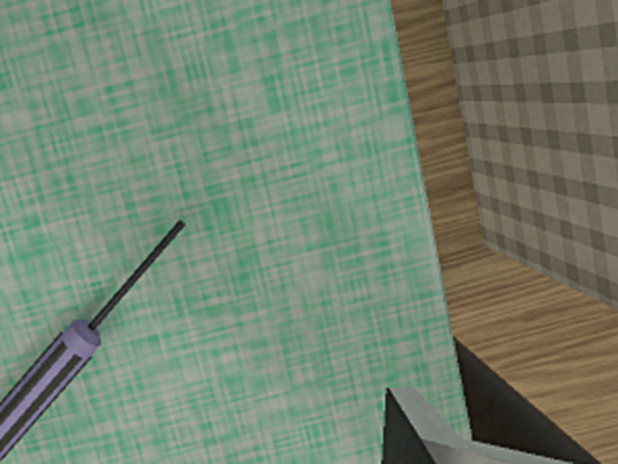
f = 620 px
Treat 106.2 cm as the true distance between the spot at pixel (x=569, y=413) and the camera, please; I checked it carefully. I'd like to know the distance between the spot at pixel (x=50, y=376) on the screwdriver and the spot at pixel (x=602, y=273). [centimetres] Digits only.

63.6

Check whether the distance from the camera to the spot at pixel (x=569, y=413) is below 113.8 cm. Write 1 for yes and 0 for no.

1

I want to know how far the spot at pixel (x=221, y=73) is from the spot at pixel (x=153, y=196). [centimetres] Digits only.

5

